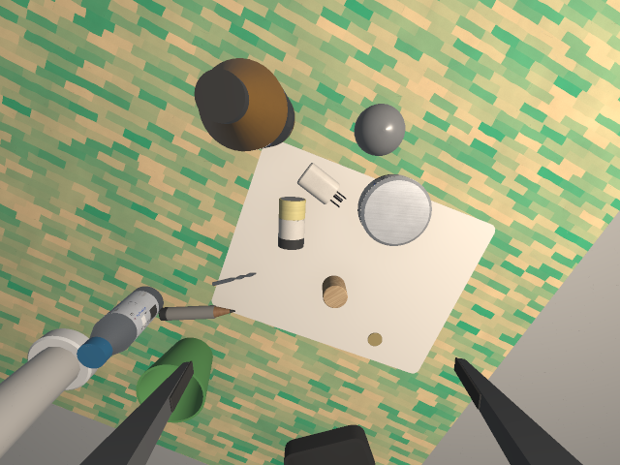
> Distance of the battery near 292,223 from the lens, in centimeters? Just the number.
40.6
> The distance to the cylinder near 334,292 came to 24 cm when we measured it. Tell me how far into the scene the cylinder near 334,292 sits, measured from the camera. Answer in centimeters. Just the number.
24
